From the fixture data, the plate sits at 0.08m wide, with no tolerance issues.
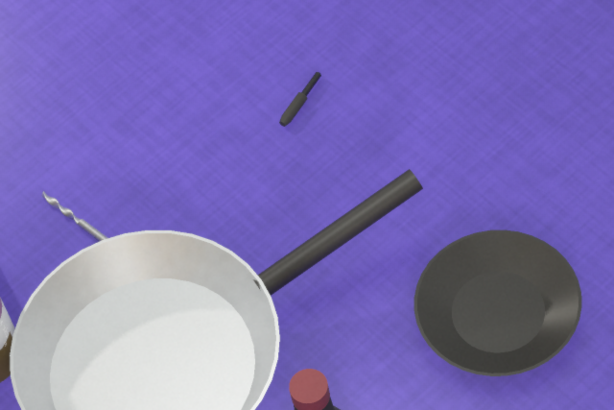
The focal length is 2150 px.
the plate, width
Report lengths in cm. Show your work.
Actual size ≈ 8.0 cm (your figure)
There's nothing to calculate: the width is 8.0 cm.
